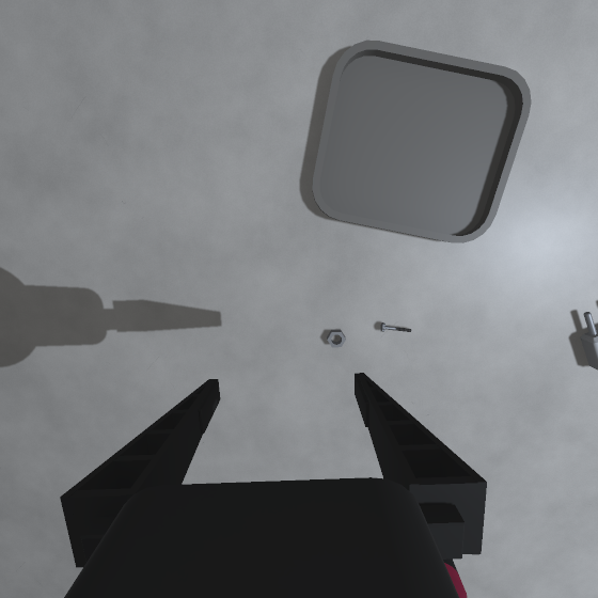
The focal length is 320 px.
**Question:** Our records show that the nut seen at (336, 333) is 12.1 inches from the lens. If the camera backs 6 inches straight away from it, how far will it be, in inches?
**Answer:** 18.1 inches.

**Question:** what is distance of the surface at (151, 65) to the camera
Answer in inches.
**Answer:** 10.5 inches.

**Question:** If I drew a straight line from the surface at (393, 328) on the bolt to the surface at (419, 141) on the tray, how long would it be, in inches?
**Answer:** 6.4 inches.

